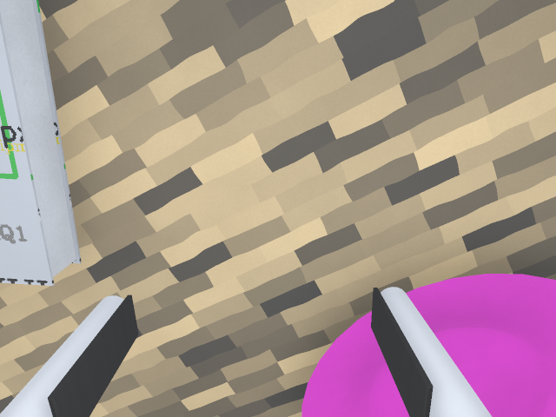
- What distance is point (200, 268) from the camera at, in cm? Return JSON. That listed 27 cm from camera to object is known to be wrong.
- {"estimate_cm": 15.1}
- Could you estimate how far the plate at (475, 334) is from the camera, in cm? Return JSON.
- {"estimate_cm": 15.2}
